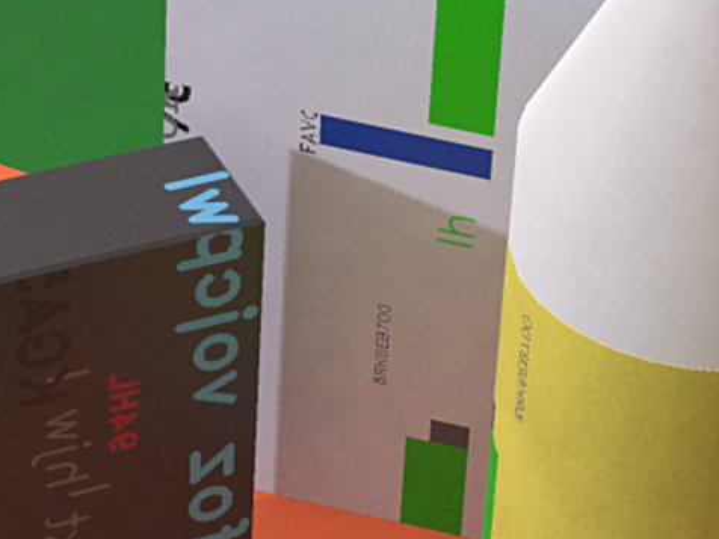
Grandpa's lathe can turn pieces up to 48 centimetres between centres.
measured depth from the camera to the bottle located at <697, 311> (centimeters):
58
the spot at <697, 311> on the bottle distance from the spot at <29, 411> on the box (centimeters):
13.3
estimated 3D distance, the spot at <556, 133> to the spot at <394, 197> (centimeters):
9.6
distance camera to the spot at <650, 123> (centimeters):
57.5
